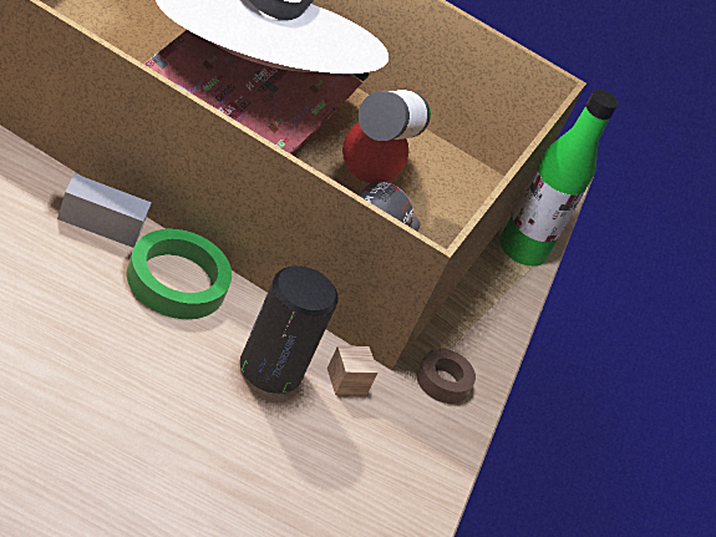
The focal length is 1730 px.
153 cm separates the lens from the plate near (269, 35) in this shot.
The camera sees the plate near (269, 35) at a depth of 153 cm.
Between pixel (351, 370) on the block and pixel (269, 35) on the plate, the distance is 34 cm.
